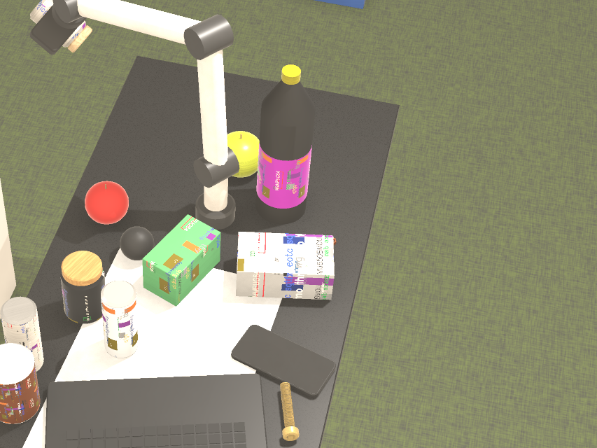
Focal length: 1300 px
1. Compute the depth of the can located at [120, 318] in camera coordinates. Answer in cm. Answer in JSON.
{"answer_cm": 195}
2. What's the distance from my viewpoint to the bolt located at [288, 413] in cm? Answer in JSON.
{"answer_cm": 196}
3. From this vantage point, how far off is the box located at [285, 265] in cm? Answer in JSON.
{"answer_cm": 210}
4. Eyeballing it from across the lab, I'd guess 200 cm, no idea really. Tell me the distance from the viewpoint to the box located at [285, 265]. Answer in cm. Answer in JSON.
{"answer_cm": 210}
